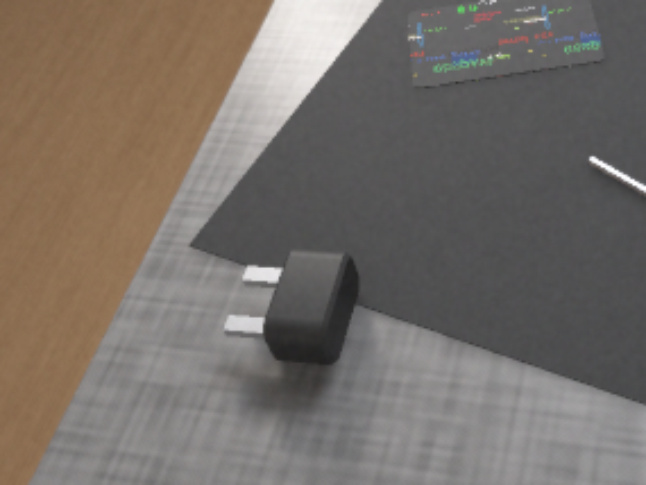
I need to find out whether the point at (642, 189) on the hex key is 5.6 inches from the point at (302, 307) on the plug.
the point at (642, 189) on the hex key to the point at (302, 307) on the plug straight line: 5.4 inches.
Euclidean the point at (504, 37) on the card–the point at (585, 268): 5.4 inches.
